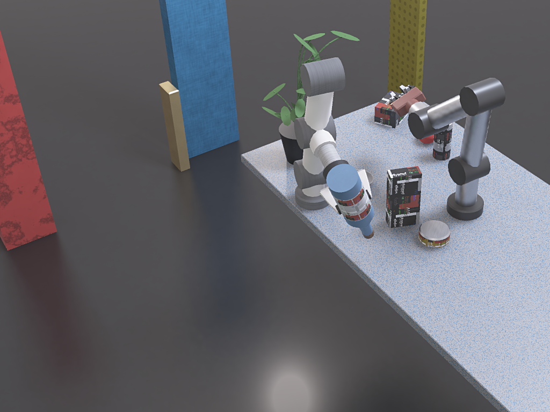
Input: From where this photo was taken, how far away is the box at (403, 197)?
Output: Maybe 2.3 metres.
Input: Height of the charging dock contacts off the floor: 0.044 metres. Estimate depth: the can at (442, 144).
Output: Around 2.56 metres.
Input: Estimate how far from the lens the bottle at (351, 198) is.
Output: The depth is 1.98 metres.
